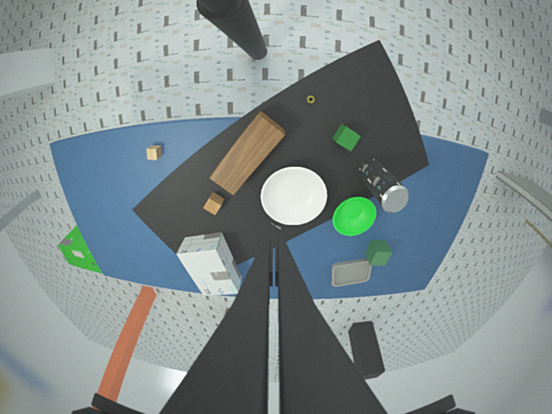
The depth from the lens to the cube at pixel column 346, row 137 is 38 cm.
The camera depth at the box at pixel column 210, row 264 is 51 cm.
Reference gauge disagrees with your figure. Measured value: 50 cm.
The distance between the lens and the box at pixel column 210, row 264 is 50 cm.
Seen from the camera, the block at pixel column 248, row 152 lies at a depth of 38 cm.
